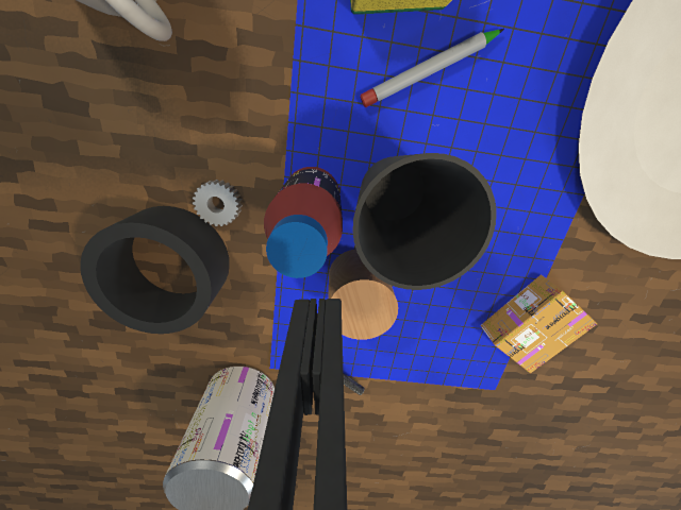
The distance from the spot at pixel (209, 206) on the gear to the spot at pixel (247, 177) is 0.04 m.
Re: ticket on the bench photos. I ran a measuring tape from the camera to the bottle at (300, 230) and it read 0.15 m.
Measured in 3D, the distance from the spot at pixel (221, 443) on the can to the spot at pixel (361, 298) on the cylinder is 0.167 m.
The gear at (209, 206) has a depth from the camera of 0.261 m.
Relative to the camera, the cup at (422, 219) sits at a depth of 0.254 m.
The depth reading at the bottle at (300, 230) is 0.15 m.
